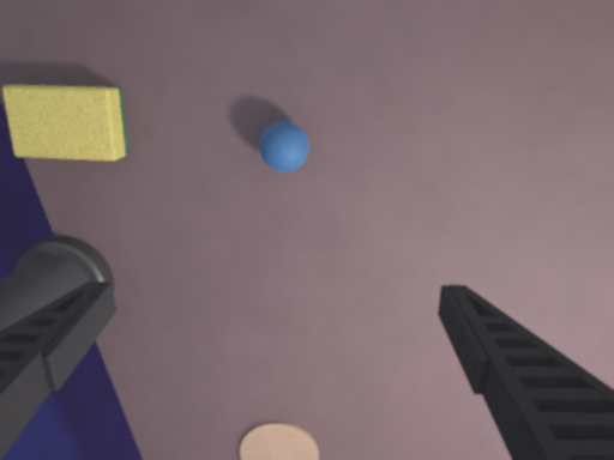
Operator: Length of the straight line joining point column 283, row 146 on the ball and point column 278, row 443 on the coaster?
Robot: 32.6 cm
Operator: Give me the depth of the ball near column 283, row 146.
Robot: 36.4 cm
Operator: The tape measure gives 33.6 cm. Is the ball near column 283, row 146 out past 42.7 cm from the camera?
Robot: Nope
